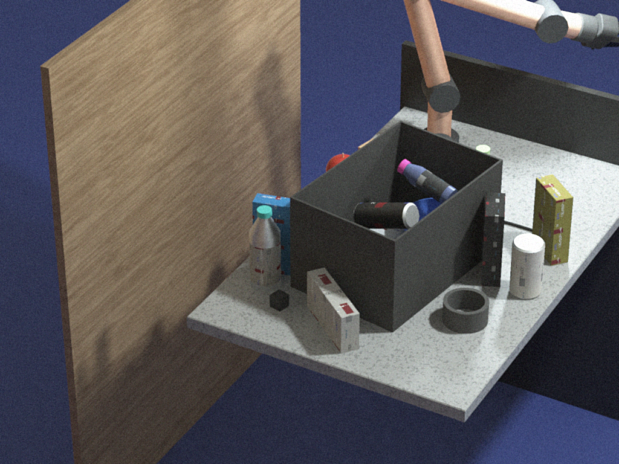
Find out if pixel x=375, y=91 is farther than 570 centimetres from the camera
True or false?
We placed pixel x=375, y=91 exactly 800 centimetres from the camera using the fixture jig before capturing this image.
true
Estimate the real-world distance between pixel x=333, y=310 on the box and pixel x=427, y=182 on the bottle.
48 centimetres
